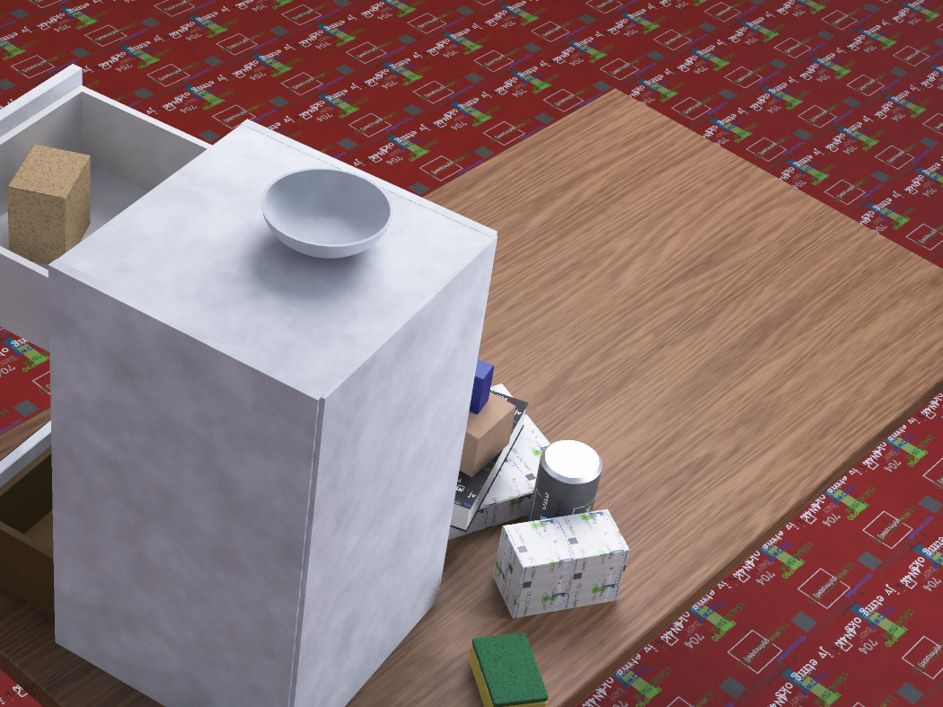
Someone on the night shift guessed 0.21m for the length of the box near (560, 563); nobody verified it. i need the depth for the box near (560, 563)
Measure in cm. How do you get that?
Actual size: about 14.7 cm
Edges: (493, 574), (629, 550)
Apparent size = sqrt((629 - 493)^2 + (574 - 550)^2) = 138 px
Focal length: about 1980 px
Depth = focal length * actual size / apparent size = 1980 * 14.7 / 138 = 210.9 cm
